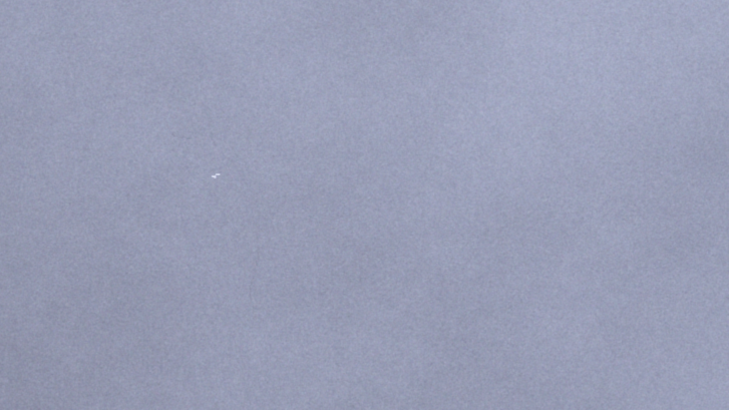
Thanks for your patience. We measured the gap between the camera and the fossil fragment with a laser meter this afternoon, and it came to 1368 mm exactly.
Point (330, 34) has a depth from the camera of 424 mm.
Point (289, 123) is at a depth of 438 mm.
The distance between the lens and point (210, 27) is 422 mm.
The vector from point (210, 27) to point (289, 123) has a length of 27 mm.
